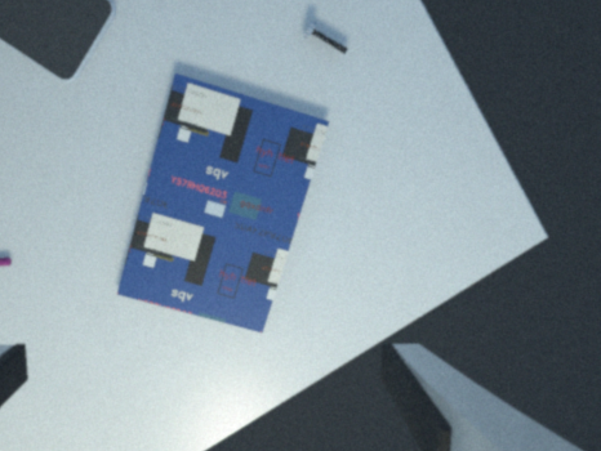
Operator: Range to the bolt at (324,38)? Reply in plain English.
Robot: The camera is separated from the bolt at (324,38) by 38.4 centimetres.
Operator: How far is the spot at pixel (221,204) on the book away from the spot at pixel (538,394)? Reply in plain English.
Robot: The segment joining the spot at pixel (221,204) on the book and the spot at pixel (538,394) has a length of 128.5 centimetres.
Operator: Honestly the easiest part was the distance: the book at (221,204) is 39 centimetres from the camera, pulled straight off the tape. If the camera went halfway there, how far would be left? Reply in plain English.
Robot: Going by the figure you gave, it's 19.5 centimetres.
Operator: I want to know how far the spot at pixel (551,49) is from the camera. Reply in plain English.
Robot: Measured from the camera, the spot at pixel (551,49) is 118.7 centimetres away.
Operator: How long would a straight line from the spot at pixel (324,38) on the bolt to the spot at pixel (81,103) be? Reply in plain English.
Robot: The Euclidean distance from the spot at pixel (324,38) on the bolt to the spot at pixel (81,103) measures 20.3 centimetres.
